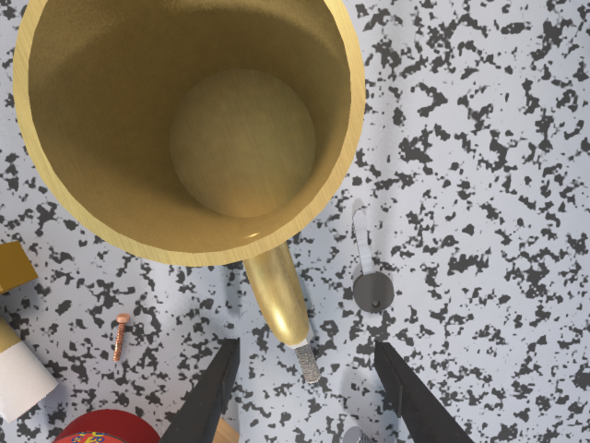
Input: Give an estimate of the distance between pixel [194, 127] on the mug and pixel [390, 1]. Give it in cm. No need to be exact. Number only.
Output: 10
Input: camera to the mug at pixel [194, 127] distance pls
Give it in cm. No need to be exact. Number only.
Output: 14
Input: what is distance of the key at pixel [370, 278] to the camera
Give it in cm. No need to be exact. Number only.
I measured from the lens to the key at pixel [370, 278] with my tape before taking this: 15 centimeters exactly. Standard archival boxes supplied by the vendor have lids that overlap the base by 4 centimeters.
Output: 15
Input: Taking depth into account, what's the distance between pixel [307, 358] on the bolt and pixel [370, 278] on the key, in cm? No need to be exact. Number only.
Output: 5
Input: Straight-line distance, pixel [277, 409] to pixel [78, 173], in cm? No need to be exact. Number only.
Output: 14
